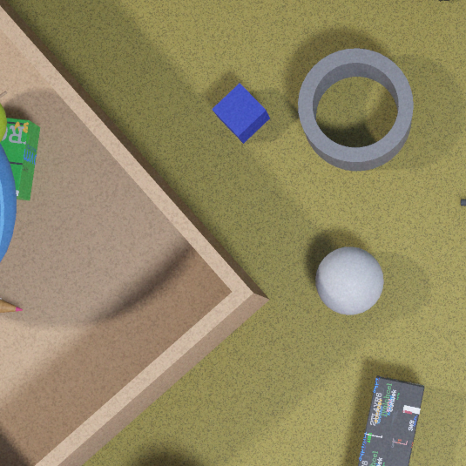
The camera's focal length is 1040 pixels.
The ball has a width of 2.3 in.
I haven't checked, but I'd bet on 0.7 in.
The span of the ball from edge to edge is 2.3 in.
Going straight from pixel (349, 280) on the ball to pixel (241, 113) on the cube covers 7.2 in.
